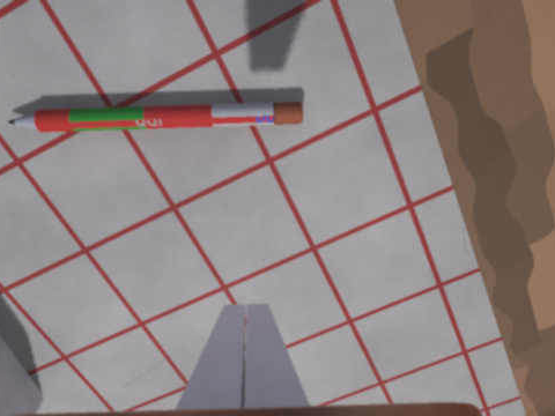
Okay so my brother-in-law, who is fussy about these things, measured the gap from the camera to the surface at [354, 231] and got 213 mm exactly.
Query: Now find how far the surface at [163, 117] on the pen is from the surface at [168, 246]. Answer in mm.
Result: Straight line: 71 mm.
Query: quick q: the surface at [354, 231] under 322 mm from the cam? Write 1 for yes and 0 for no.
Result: 1
